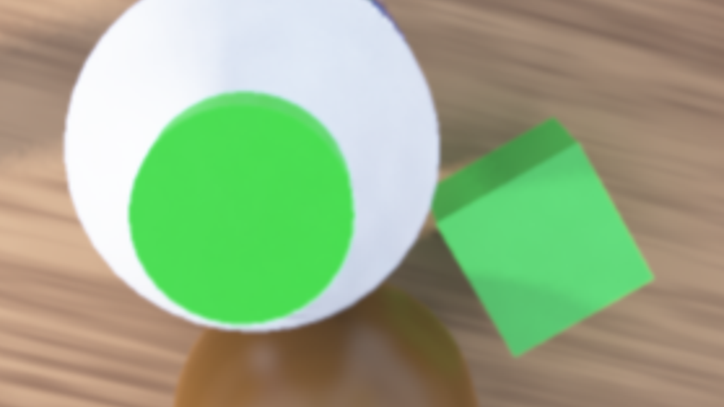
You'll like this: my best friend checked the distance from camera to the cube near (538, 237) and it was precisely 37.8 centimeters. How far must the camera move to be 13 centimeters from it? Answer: 24.8 centimeters.
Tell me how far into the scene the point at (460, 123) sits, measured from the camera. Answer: About 41.2 centimeters.
